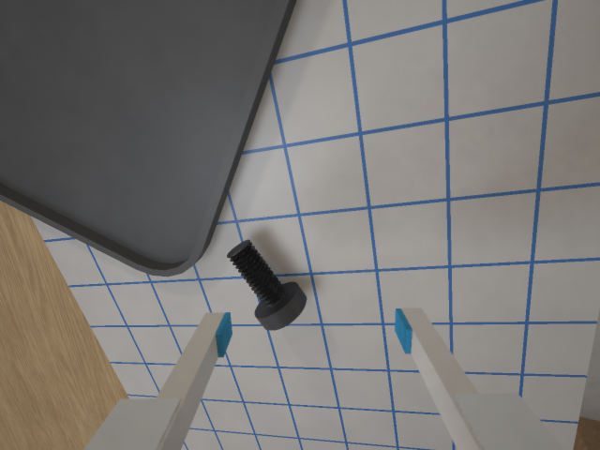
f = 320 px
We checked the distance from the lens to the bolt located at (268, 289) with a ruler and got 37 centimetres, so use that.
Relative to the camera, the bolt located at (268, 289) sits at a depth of 37 centimetres.
